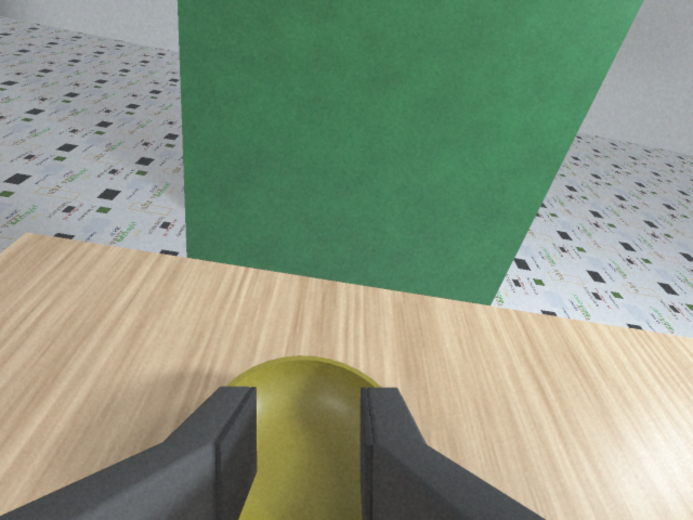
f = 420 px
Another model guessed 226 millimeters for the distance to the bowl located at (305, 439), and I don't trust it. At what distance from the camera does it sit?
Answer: 210 millimeters.
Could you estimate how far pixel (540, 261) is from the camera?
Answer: 2101 millimeters.
